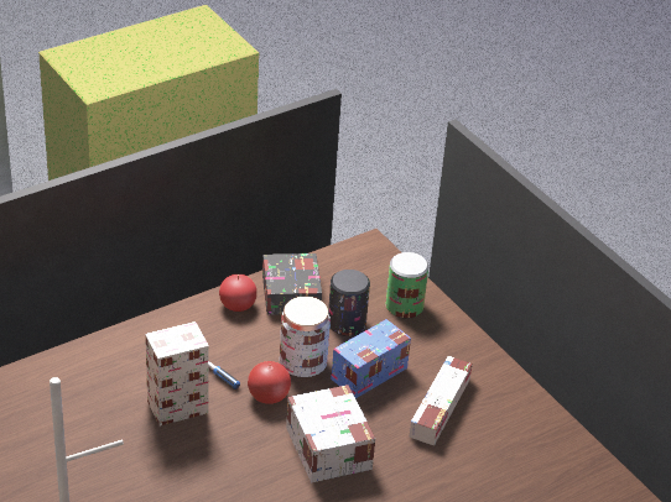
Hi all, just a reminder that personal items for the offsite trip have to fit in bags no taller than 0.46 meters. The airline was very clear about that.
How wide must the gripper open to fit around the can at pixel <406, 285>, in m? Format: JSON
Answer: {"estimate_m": 0.07}
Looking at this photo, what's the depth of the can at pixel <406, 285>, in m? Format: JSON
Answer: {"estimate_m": 3.01}
